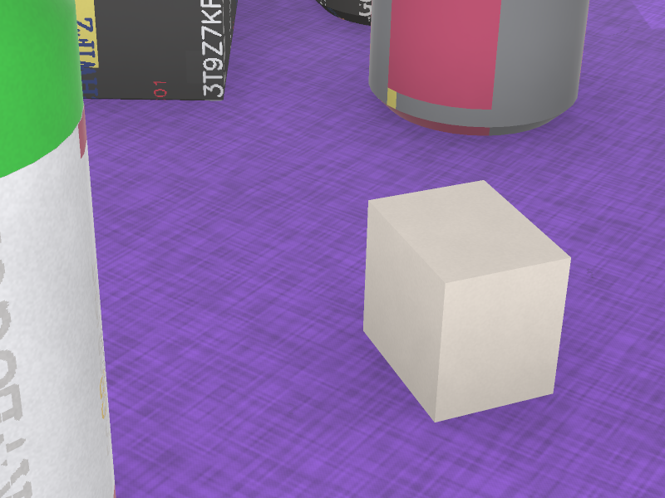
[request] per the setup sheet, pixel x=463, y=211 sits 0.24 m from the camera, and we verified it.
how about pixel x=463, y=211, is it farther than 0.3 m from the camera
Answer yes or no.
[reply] no
